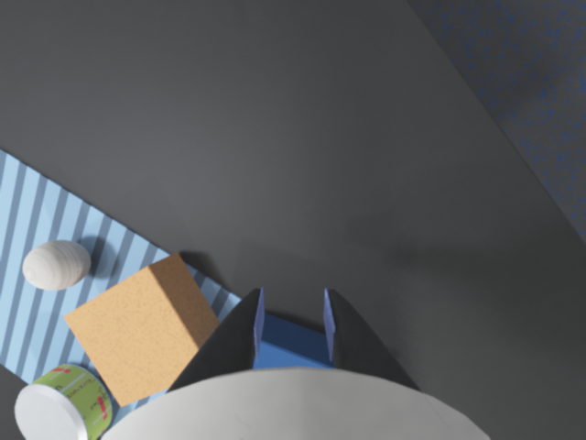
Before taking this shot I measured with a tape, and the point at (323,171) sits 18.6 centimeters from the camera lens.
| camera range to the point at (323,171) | 18.6 centimeters |
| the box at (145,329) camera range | 20.1 centimeters |
